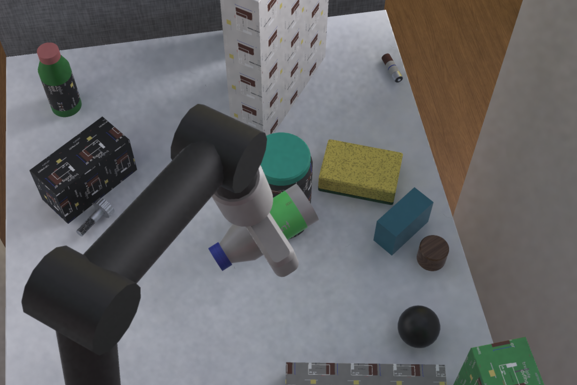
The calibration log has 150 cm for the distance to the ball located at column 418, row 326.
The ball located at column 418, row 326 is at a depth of 150 cm.
